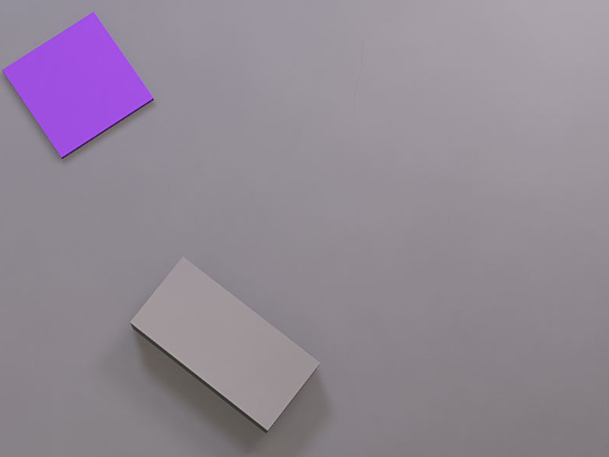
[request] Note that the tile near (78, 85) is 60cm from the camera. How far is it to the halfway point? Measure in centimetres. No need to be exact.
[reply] 30
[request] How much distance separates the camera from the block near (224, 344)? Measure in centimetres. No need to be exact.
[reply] 56
